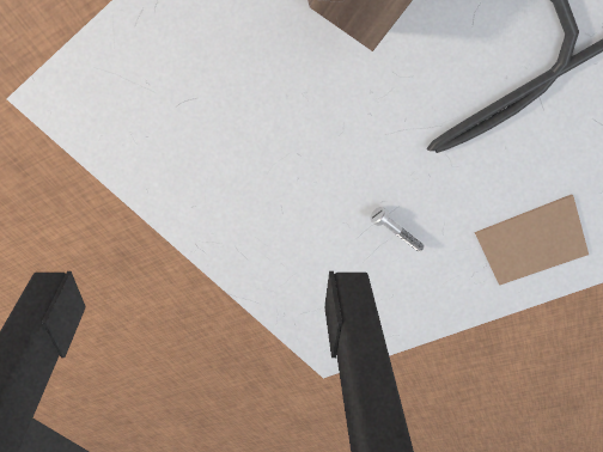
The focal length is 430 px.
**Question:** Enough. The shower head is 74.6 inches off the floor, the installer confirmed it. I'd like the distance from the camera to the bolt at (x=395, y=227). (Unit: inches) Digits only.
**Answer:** 13.8

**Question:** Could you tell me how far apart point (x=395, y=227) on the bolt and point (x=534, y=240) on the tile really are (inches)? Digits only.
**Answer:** 4.9

